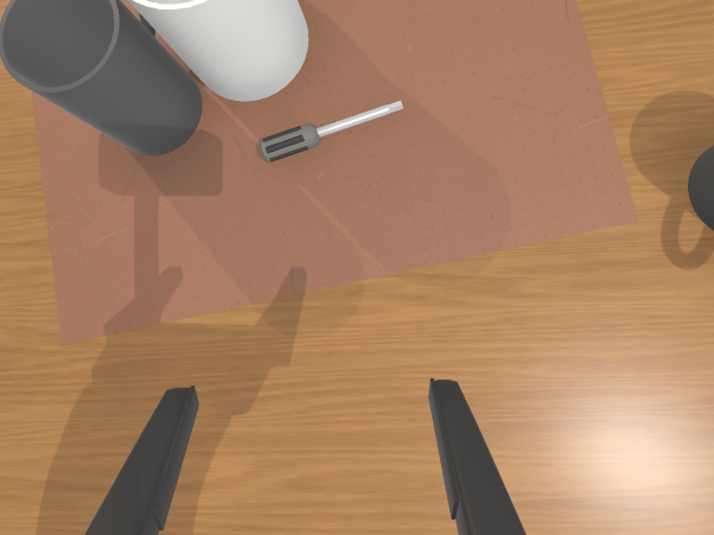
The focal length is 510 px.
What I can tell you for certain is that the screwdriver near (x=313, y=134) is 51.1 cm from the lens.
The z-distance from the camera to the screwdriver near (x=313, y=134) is 51.1 cm.
